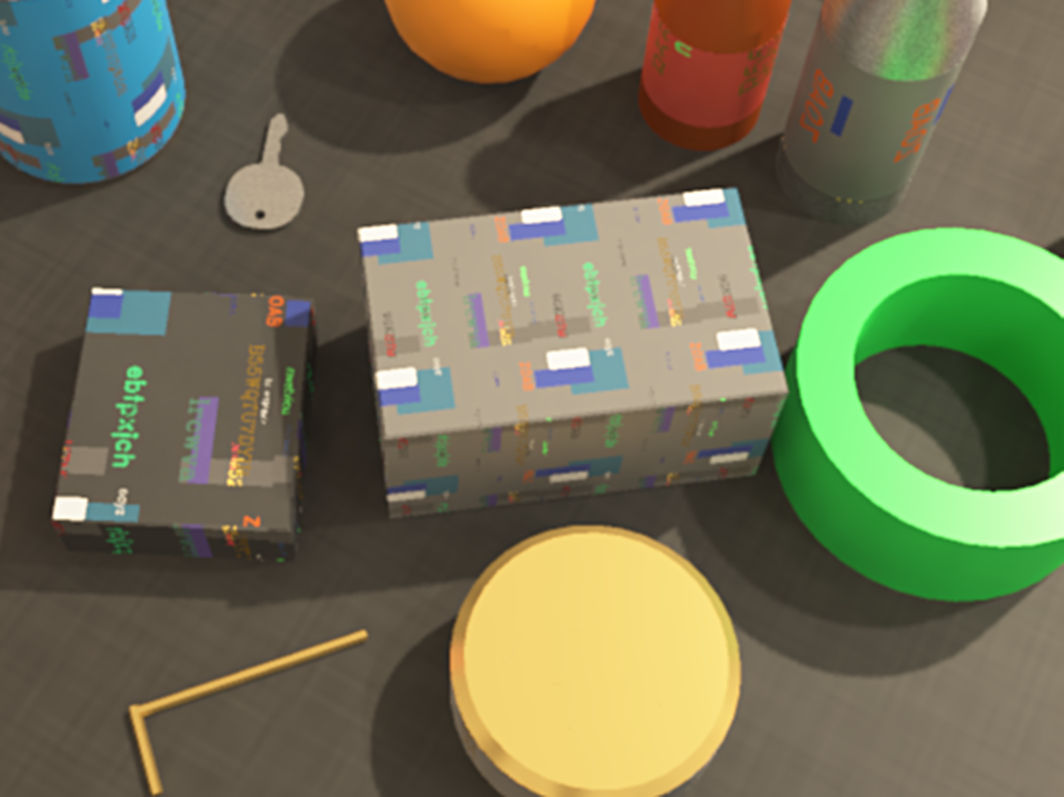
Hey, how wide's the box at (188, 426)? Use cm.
7.6 cm
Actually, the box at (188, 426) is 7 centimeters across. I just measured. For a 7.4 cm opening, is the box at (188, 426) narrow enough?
yes
